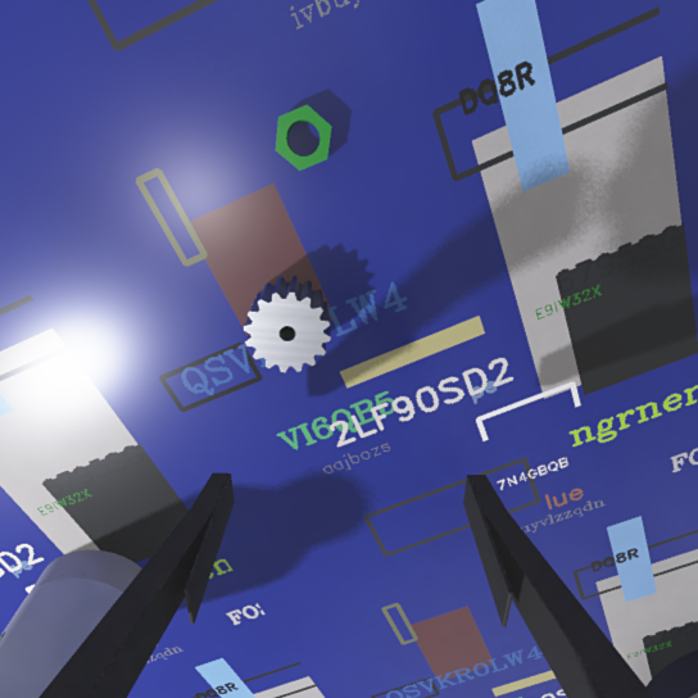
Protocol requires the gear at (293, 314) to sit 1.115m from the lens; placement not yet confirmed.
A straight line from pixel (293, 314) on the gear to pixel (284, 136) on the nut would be 0.054m long.
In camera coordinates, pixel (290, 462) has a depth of 0.195m.
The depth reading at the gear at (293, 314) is 0.146m.
